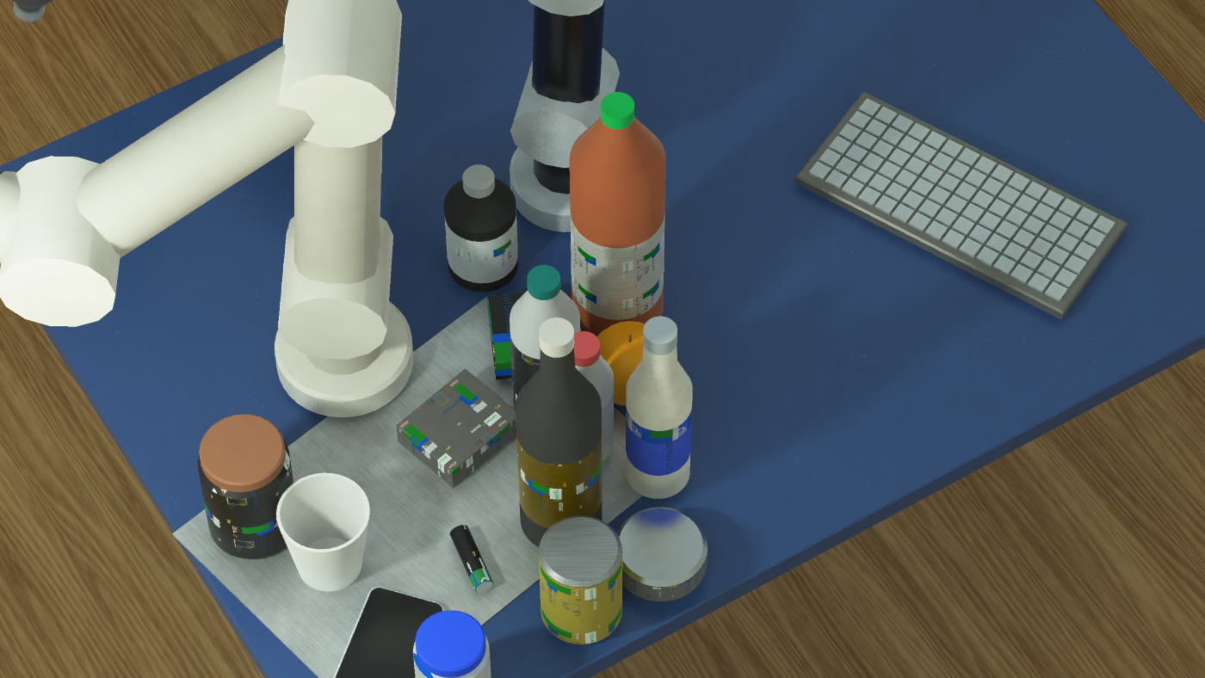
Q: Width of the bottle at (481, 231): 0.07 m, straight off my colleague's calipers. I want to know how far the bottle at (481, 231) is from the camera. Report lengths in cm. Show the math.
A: True span ~ 7.0 cm (your figure)
Endpoints: (446, 230), (516, 226)
Span in pixels = sqrt((516 - 446)**2 + (230 - 226)**2) = 70 px
Focal length ~ 3480 px
Depth = focal length * true span / span in pixels = 3480 * 7.0 / 70 = 348.0 cm
